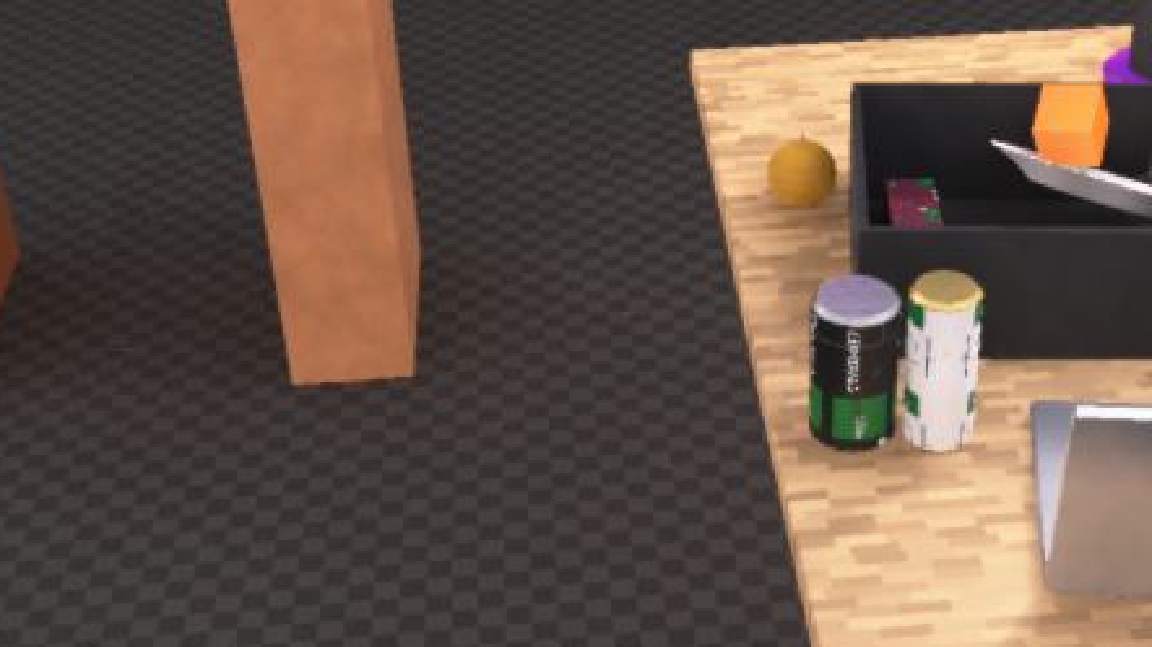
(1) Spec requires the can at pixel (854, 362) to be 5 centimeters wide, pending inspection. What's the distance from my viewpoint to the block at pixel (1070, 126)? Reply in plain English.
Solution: Approximately 161 centimeters.
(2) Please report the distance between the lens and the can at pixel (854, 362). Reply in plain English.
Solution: Roughly 139 centimeters from the viewpoint.
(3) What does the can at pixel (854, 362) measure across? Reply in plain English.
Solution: Somewhere near 6 centimeters.
